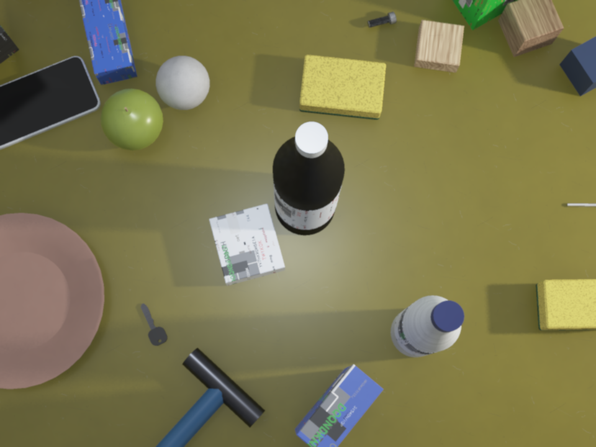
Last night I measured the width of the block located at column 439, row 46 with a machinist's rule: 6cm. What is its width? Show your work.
True span = 6.0 cm (your figure)
Answer: 6.0 cm
